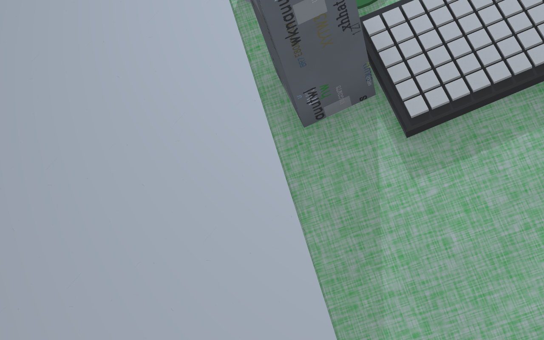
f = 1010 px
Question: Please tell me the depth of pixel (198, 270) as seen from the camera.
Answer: 1529 mm

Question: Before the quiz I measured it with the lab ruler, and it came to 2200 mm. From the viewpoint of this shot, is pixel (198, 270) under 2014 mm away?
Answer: no

